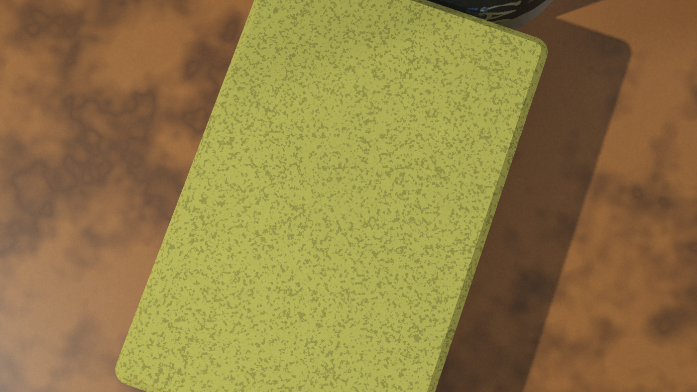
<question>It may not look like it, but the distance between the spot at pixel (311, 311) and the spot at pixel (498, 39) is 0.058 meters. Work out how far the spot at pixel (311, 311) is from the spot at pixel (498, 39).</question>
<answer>0.058 meters, going by the figure you gave.</answer>
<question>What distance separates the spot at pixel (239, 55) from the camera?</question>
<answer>The camera is 0.168 meters from the spot at pixel (239, 55).</answer>
